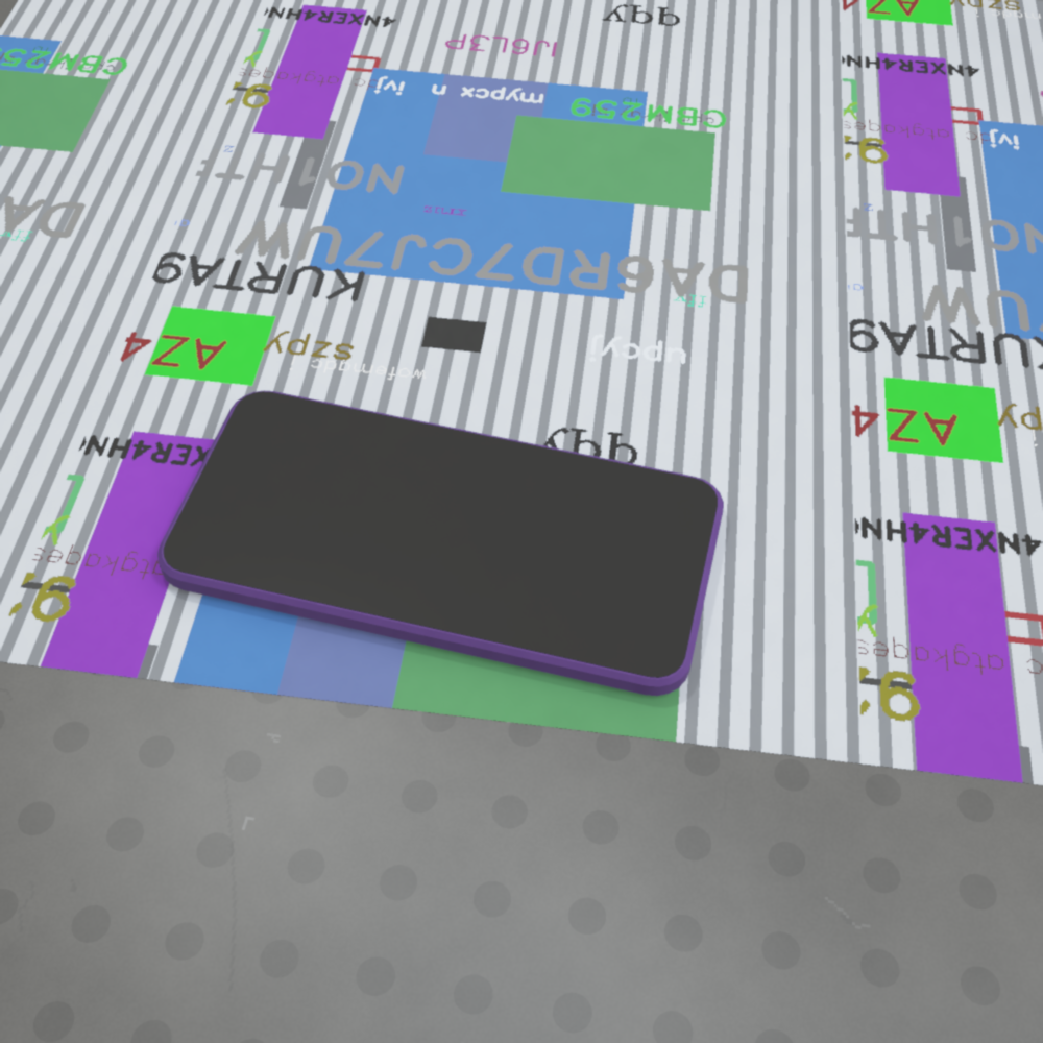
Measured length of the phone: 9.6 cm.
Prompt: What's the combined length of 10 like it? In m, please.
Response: That comes to 0.96 m.

